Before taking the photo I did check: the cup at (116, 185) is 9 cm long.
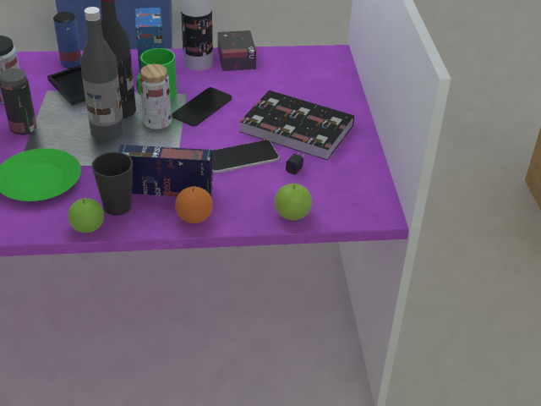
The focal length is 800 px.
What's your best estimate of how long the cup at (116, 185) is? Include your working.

Physical size ≈ 9.0 cm (as stated)
So the length is 9.0 cm.
